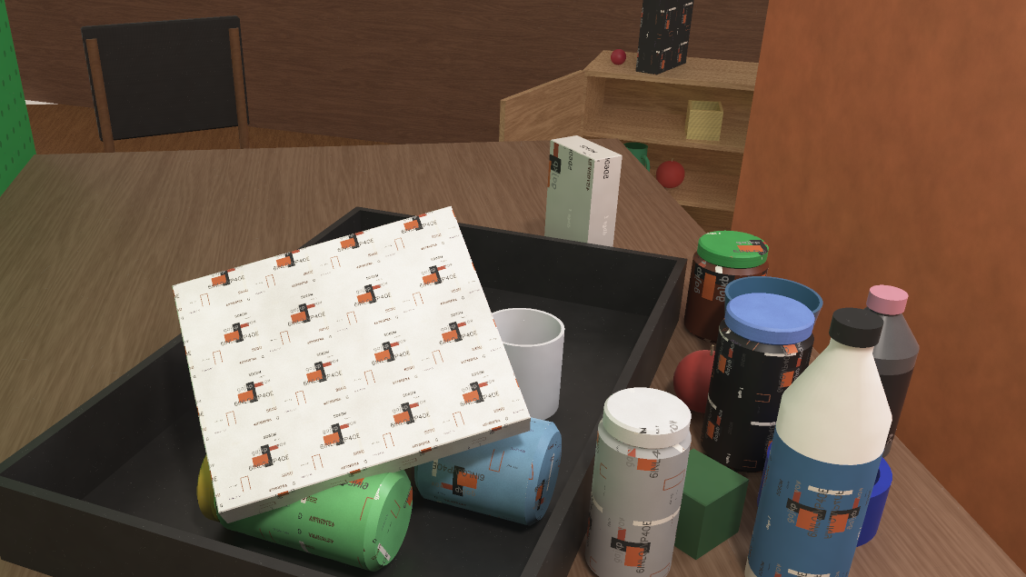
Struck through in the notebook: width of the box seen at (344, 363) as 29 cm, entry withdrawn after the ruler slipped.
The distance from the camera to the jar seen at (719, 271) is 99.2 cm.
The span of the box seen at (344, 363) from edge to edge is 22.6 cm.
